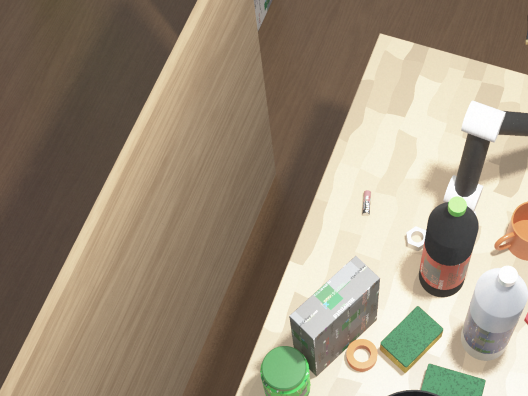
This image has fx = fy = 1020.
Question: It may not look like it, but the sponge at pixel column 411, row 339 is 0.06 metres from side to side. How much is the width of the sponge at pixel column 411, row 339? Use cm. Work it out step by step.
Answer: Real size = 6.0 cm (from the question)
So the width is 6.0 cm.
